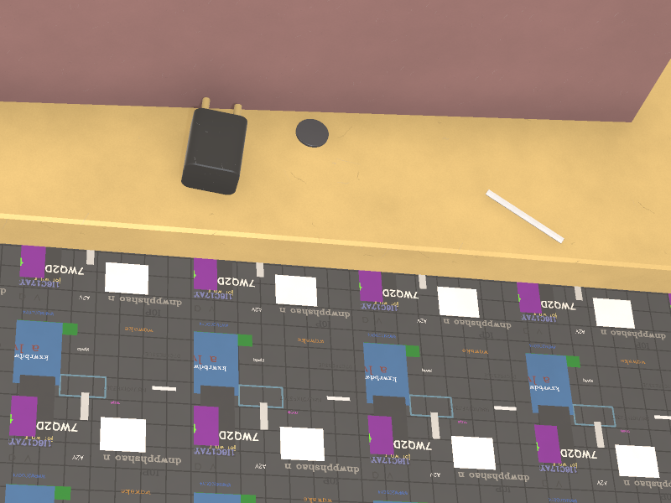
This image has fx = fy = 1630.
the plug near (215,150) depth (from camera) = 929 mm
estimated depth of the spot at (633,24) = 955 mm
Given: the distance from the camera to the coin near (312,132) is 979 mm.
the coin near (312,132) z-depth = 979 mm
